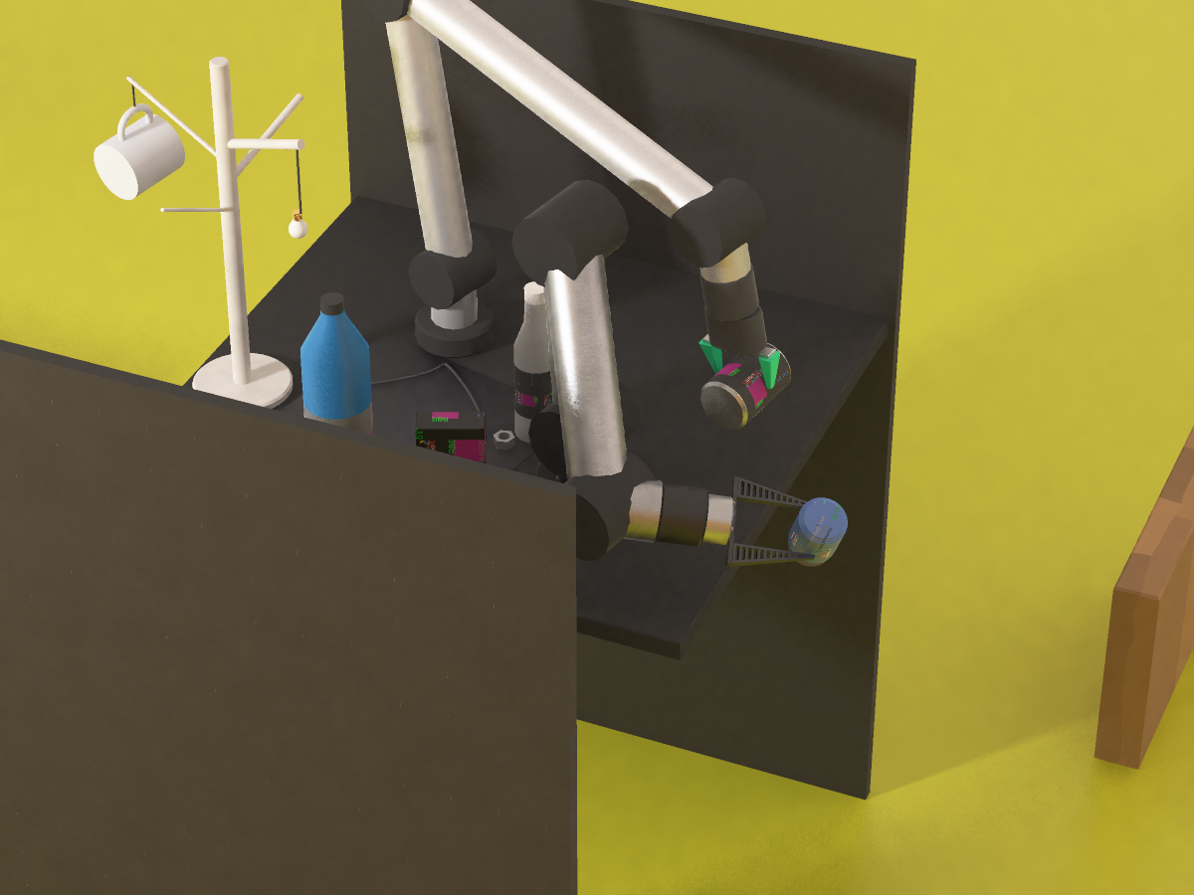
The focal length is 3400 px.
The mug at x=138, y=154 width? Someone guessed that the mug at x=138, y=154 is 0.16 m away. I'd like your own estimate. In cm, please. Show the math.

Distance ≈ 457.4 cm
Endpoints: (99, 174), (171, 126)
Size in pixels = sqrt((171 - 99)^2 + (174 - 126)^2) = 87 px
Actual size = distance * size in pixels / focal length = 457.4 * 87 / 3400 = 11.7 cm
